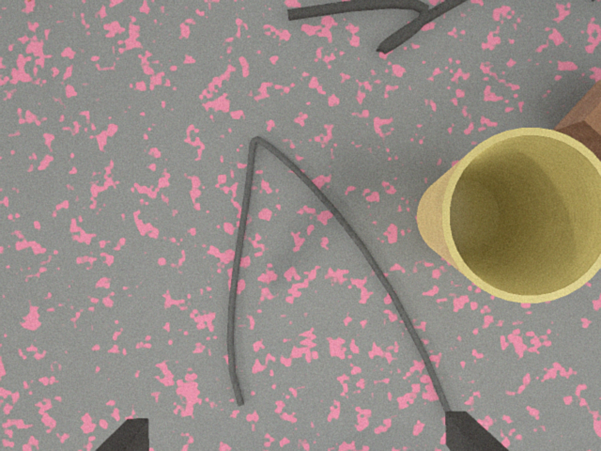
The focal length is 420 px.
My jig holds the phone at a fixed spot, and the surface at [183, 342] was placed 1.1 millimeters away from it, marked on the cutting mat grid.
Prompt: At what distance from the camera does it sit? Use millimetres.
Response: Roughly 248 millimeters. The 1.1 millimeters figure must have the wrong number or unit.

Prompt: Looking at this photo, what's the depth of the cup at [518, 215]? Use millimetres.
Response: 223 millimeters

